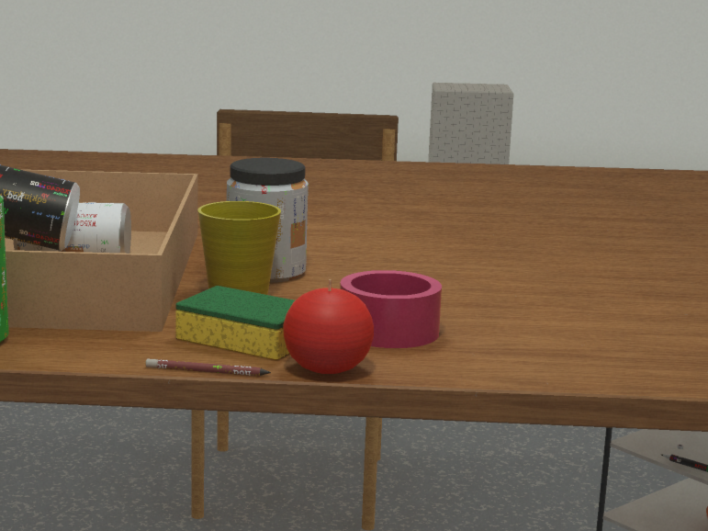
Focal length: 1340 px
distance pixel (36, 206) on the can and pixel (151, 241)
23.1 centimeters
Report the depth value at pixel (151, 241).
158.3 centimeters
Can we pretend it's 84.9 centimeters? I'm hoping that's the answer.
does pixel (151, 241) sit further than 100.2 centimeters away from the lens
Yes
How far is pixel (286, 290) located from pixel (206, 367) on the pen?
26.7 centimeters
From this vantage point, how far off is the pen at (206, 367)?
116.2 centimeters
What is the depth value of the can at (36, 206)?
137.2 centimeters
